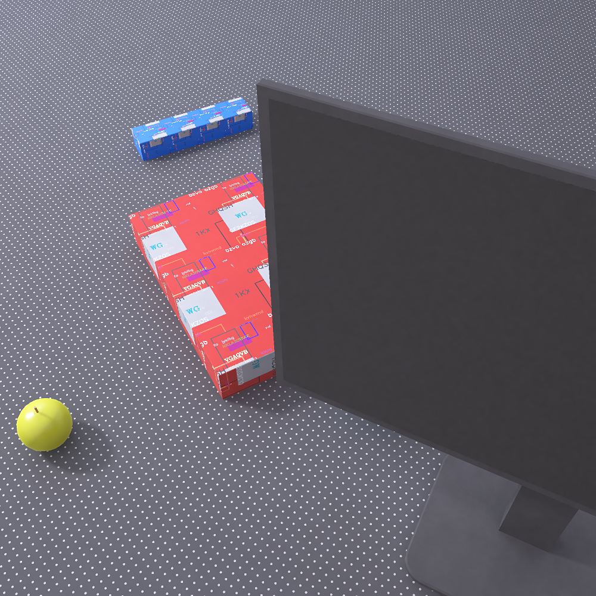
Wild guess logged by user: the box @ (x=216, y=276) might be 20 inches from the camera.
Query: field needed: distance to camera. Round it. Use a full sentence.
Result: The distance between the lens and the box @ (x=216, y=276) is 38 inches.
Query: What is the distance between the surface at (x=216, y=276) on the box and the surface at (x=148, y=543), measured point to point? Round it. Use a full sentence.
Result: The direct distance between the surface at (x=216, y=276) on the box and the surface at (x=148, y=543) works out to 14 inches.
